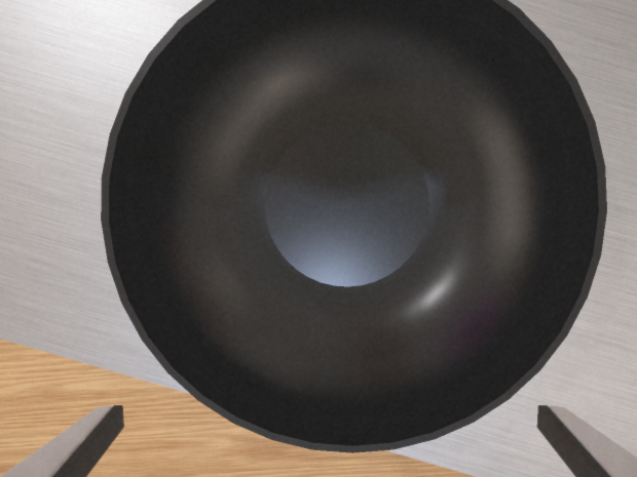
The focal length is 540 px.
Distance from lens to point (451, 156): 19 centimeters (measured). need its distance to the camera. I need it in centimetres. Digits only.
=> 19
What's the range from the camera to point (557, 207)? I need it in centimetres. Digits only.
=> 17
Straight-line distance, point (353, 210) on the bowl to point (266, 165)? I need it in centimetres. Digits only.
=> 4
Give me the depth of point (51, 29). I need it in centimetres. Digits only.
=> 19
